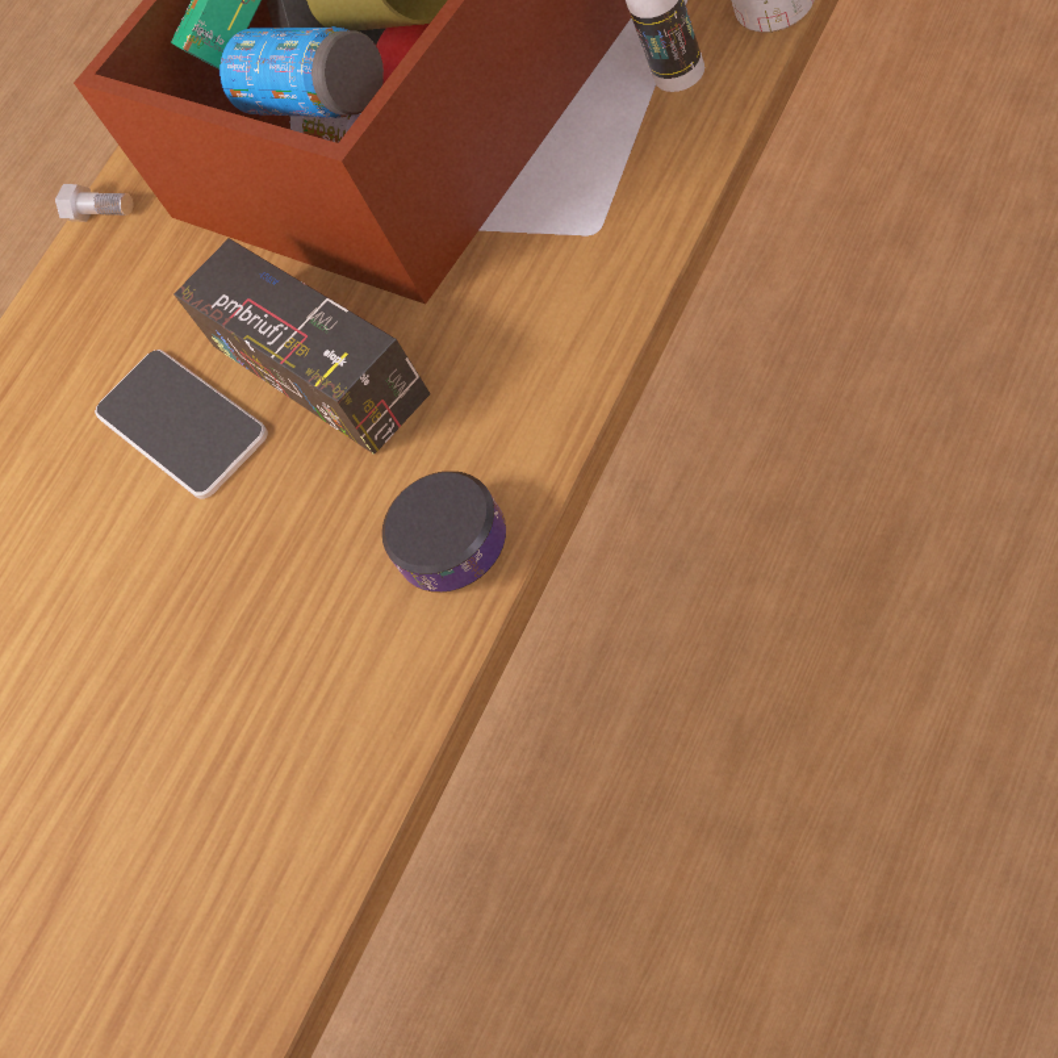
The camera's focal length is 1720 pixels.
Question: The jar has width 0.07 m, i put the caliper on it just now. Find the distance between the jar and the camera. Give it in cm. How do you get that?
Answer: Actual size ≈ 7.0 cm (as stated)
Endpoints: (301, 28), (301, 116)
Size in pixels = 116 - 28 = 88 px
Distance = focal length * actual size / size in pixels = 1720 * 7.0 / 88 = 136.8 cm
